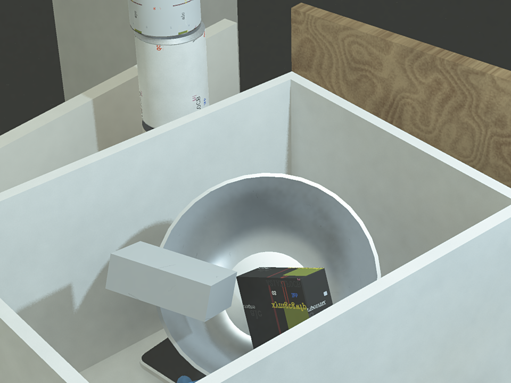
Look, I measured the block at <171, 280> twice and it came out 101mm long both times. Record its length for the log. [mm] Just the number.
101
